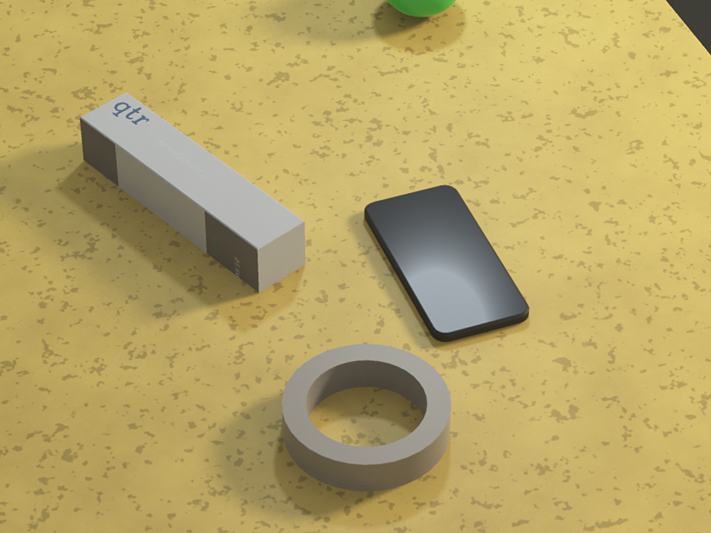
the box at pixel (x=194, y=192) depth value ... 173 centimeters
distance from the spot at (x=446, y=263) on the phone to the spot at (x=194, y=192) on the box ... 18 centimeters
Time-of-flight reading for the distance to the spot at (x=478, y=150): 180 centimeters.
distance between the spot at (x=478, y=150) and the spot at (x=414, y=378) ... 25 centimeters
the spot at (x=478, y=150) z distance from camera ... 180 centimeters
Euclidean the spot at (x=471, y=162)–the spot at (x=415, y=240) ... 10 centimeters
